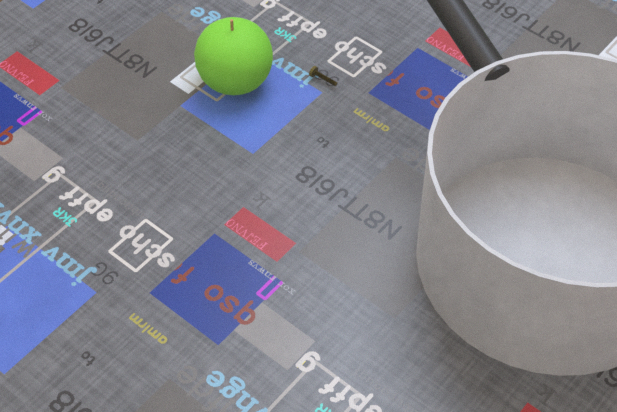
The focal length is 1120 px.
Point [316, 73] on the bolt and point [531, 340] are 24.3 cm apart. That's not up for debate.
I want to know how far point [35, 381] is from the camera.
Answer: Approximately 59.8 cm.
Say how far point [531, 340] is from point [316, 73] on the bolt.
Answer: 24.3 cm.
